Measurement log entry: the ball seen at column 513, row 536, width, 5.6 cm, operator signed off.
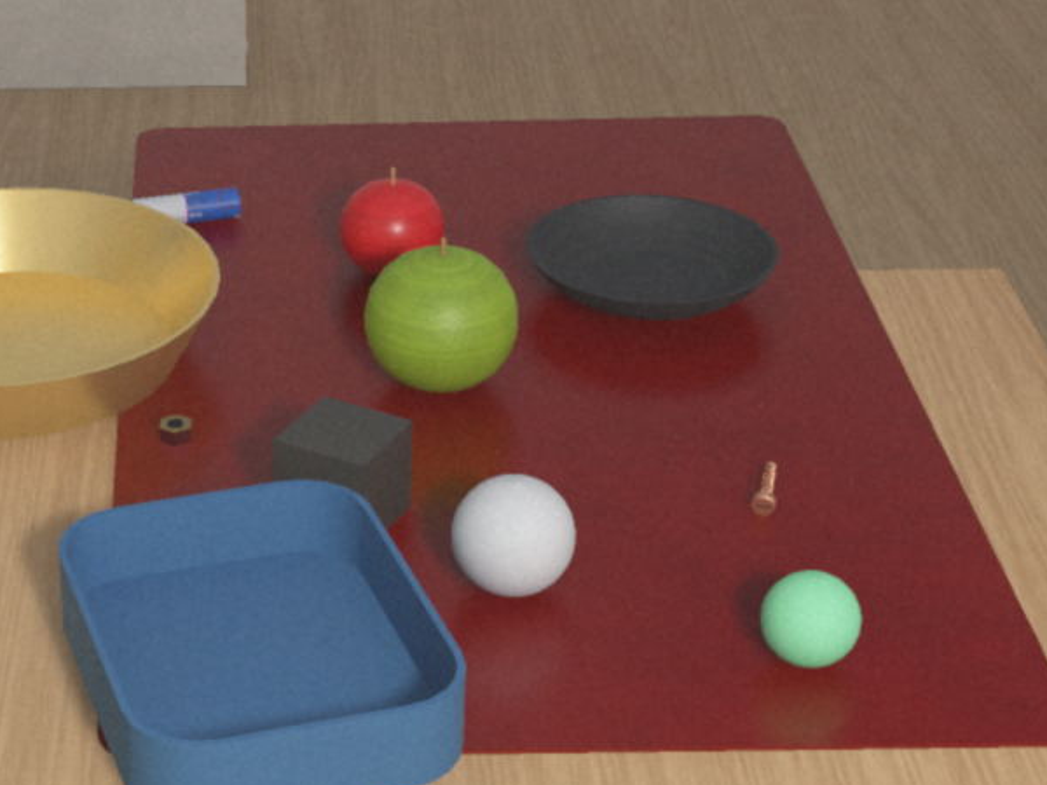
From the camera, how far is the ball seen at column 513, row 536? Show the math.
Physical span = 5.6 cm (your figure)
Edge pixels: (452, 535), (574, 535)
Apparent span = 574 - 452 = 122 px
Focal length ≈ 2490 px
Depth = focal length · physical span / apparent span = 2490 · 5.6 / 122 = 114.3 cm
